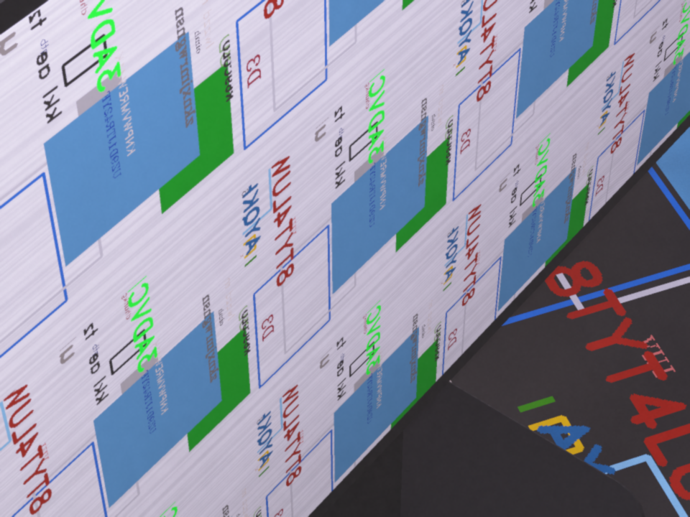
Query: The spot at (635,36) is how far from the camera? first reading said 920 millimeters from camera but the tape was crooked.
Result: 716 millimeters.
